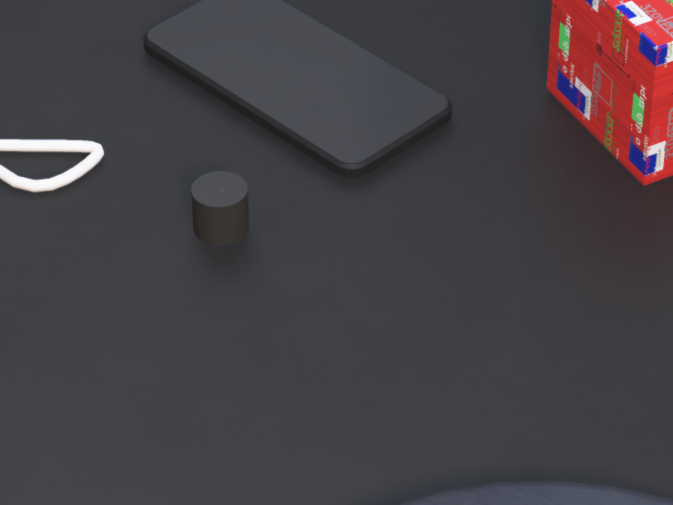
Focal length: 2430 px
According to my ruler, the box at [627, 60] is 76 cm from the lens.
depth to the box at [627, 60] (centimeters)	76
